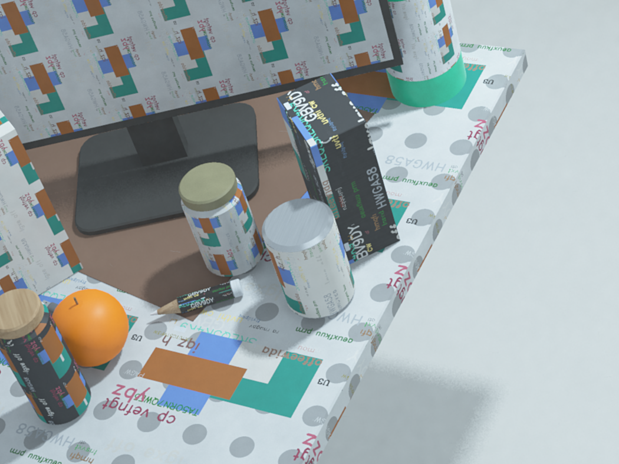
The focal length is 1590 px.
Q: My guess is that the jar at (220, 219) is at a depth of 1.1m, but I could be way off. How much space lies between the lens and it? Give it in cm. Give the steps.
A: True size: about 12.6 cm
Opposite edges: (199, 166), (243, 272)
Size in the image = sqrt((243 - 199)^2 + (272 - 166)^2) = 115 px
Distance from the camera = focal length * true size / size in the image = 1590 * 12.6 / 115 = 174.2 cm
